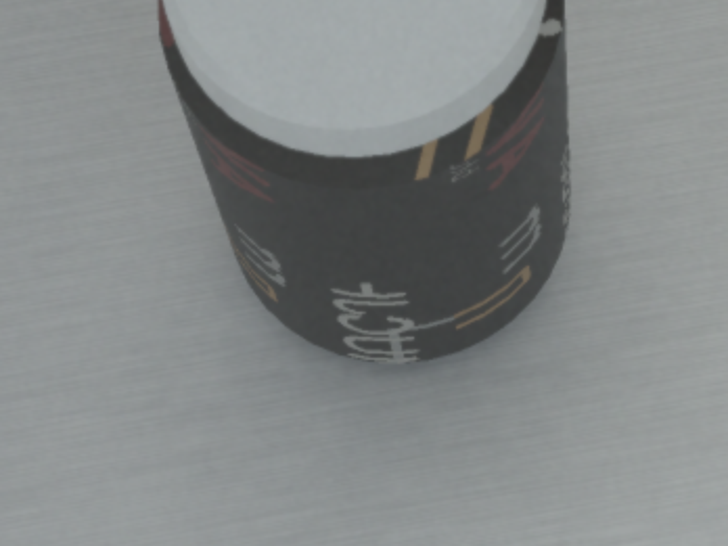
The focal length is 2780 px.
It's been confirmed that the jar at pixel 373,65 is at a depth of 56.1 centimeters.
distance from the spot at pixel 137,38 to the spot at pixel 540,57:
17.9 centimeters
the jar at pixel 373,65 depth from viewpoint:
56.1 centimeters
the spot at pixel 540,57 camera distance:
58.5 centimeters
